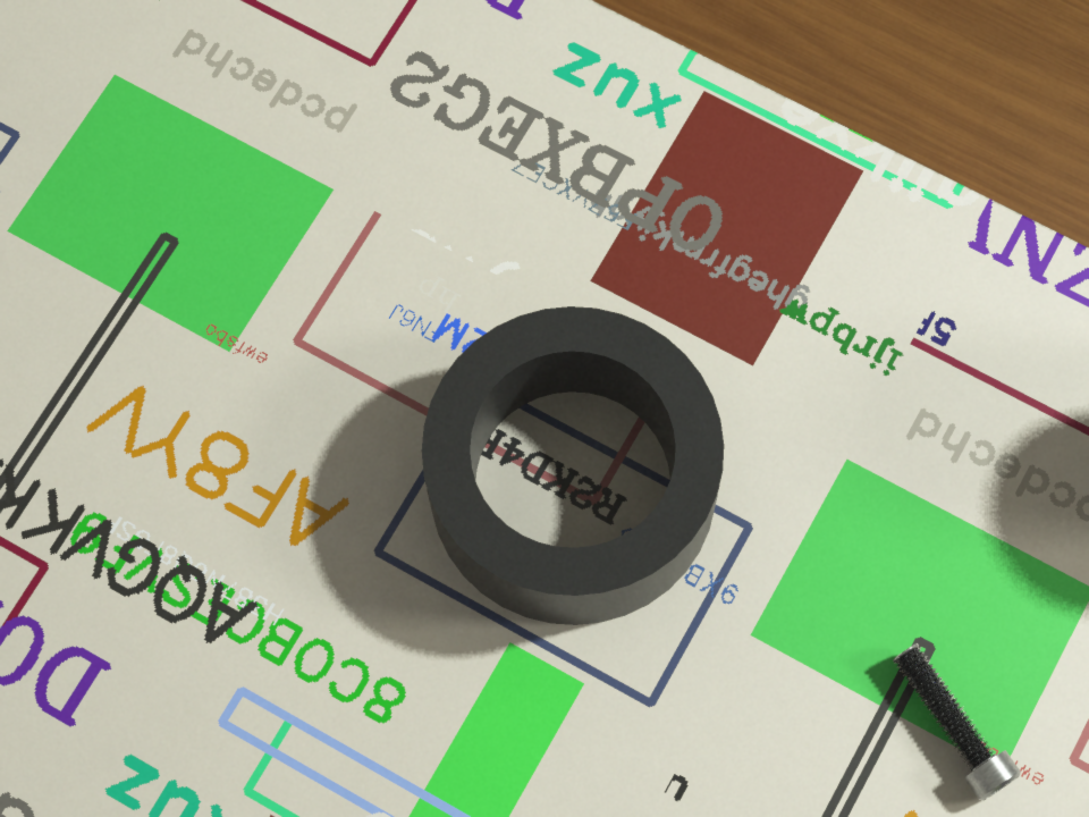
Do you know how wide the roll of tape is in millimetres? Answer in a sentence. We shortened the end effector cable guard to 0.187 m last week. Measured across, the roll of tape comes to 110 mm.
